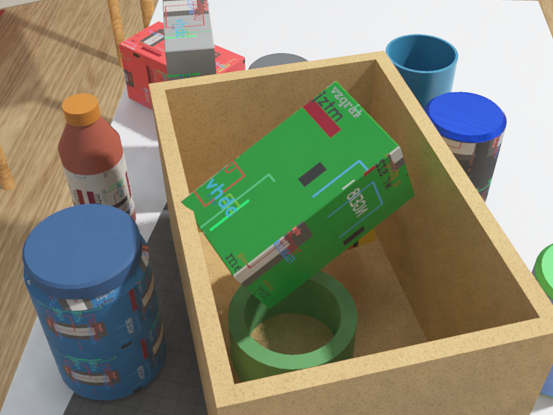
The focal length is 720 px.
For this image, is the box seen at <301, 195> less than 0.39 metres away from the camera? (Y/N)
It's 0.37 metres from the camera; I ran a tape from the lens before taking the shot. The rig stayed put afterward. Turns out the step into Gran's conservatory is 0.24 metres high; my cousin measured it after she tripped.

Y

